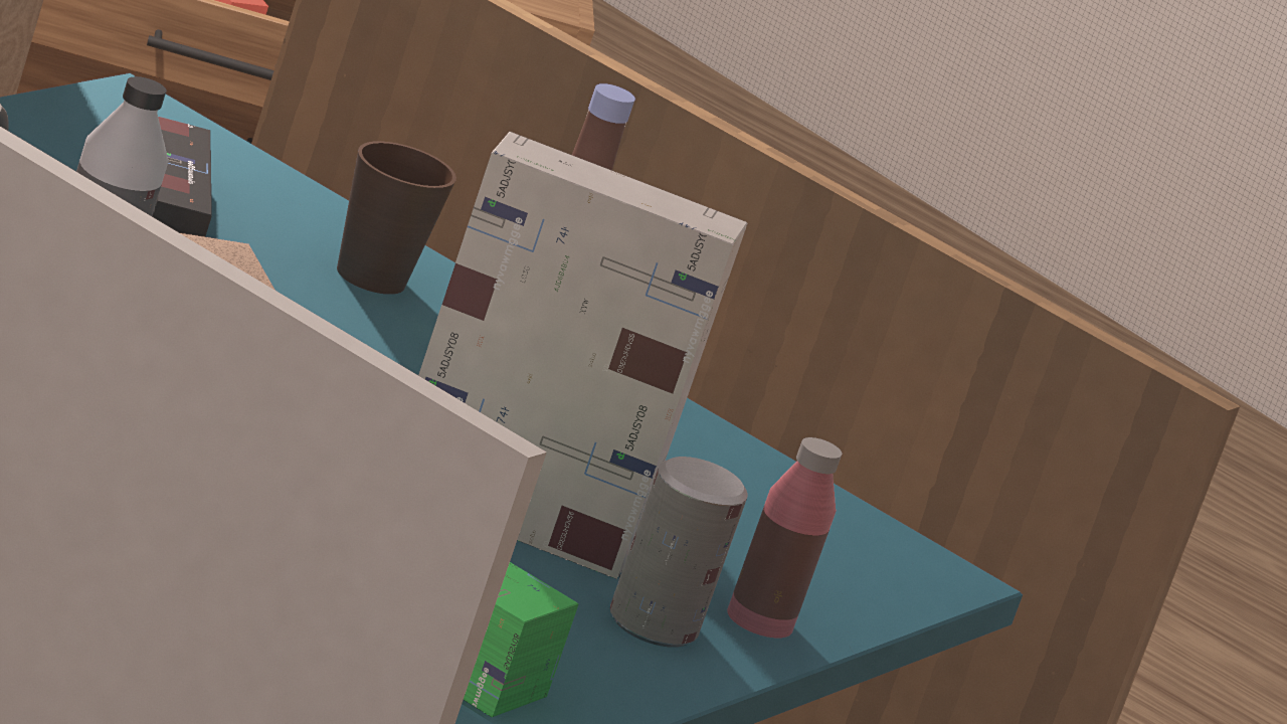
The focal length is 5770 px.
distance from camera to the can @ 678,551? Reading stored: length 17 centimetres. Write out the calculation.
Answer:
True size = 17.0 cm (from the question)
Opposite edges: (646, 640), (710, 461)
Size in pixels = √((710 - 646)² + (640 - 461)²) = 190 px
Distance from the camera = focal length × true size / size in pixels = 5770 × 17.0 / 190 = 516.3 cm
